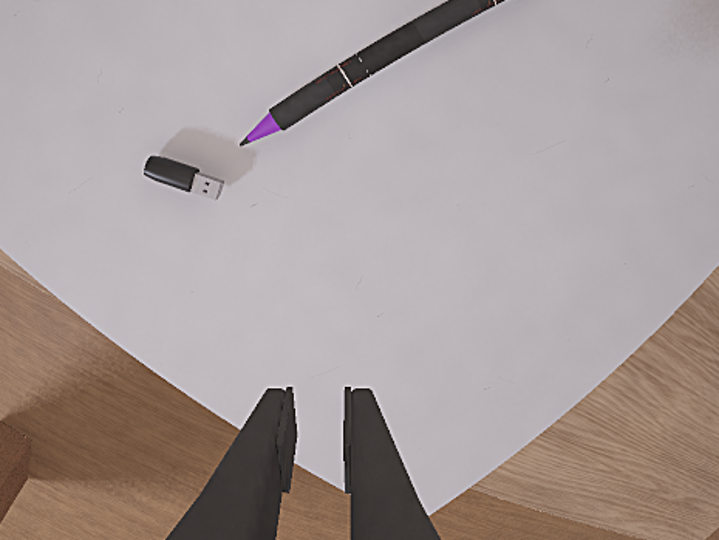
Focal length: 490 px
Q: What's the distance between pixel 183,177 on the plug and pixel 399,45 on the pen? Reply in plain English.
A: ~10.1 cm
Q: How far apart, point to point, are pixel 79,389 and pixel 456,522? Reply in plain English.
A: That's roughly 121.3 cm.
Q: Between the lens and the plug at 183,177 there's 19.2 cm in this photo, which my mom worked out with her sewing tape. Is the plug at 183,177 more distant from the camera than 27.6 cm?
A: No.
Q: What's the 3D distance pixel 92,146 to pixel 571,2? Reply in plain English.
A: It comes to 22.1 cm.
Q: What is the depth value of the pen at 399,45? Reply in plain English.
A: 17.4 cm.
